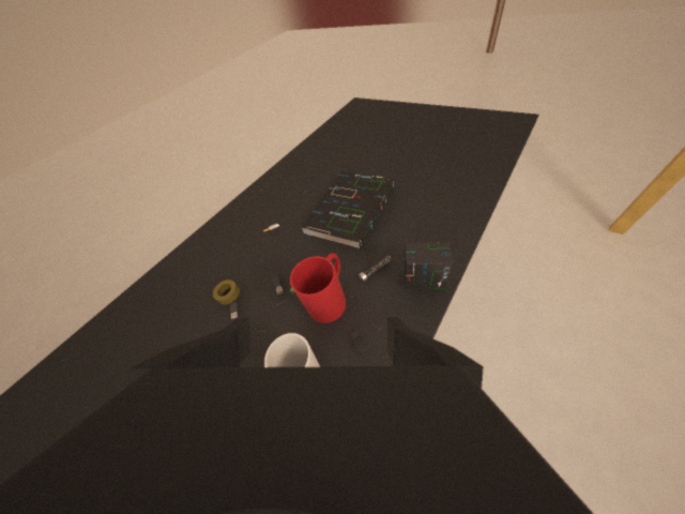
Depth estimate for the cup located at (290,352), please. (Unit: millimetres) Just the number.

410

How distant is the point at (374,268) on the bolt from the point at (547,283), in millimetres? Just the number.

974

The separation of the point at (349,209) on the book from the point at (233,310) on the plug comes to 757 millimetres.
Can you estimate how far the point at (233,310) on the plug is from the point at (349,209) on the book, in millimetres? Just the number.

757

